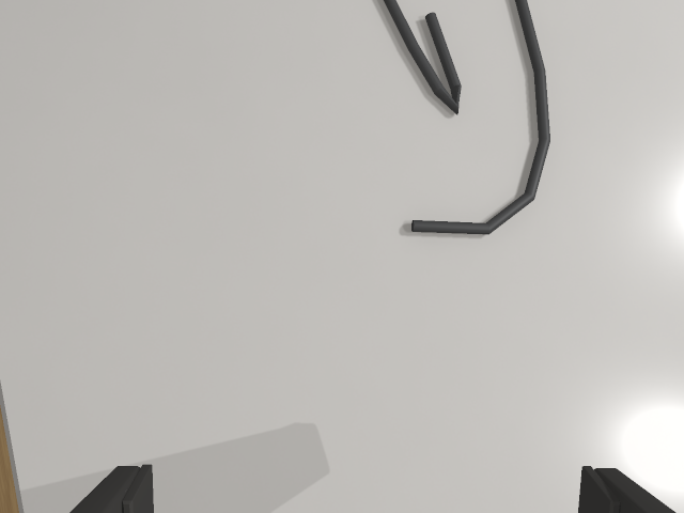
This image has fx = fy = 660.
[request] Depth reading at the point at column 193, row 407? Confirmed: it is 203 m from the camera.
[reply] 203 m can't be right. It looks like about 203 millimetres.
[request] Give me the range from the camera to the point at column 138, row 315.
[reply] ~207 millimetres
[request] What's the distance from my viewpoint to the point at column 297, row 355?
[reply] ~209 millimetres
